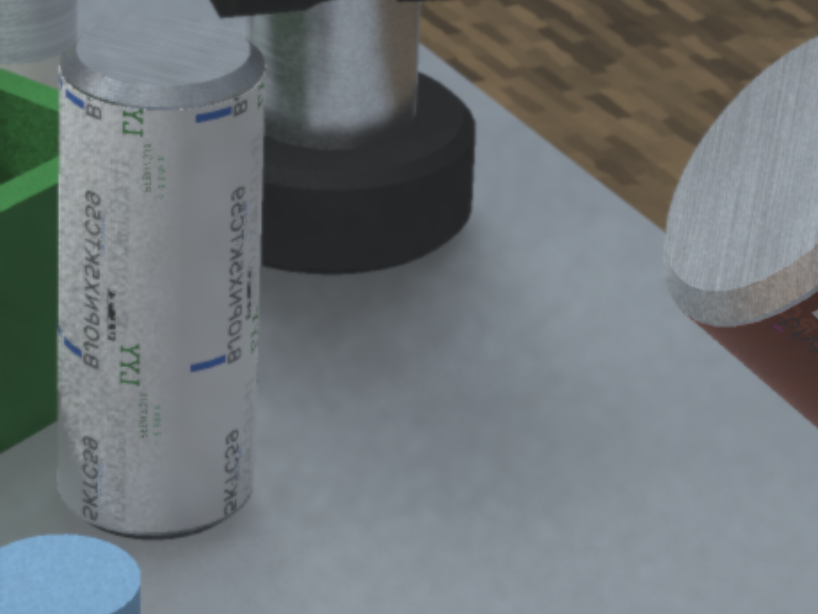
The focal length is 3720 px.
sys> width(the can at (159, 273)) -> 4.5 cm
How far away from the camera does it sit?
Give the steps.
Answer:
True span = 4.5 cm (given)
Edge pixels: (60, 276), (259, 277)
Span in the image = √((259 - 60)² + (277 - 276)²) = 199 px
Depth = focal length × true span / span in the image = 3720 × 4.5 / 199 = 84.1 cm
